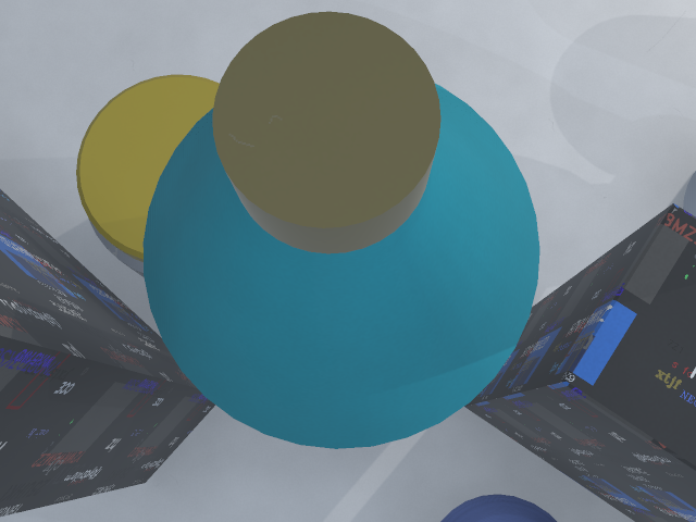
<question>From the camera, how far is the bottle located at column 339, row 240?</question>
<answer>around 4.6in</answer>
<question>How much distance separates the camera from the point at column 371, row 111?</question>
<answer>around 4.4in</answer>
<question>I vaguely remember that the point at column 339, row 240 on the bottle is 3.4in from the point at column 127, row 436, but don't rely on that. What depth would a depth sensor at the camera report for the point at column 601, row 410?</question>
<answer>around 8.3in</answer>
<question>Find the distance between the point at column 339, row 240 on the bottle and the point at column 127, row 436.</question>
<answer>around 8.4in</answer>
